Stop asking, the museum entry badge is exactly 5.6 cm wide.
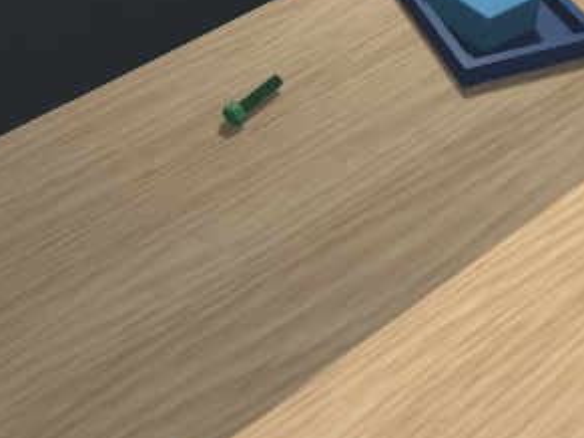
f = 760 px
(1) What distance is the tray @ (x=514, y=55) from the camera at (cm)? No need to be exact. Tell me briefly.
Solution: 45 cm, roughly.
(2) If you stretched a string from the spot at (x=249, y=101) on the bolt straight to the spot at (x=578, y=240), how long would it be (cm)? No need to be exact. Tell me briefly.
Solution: Close to 20 cm.
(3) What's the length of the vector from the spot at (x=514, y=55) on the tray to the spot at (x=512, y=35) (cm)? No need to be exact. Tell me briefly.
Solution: I get 3 cm.
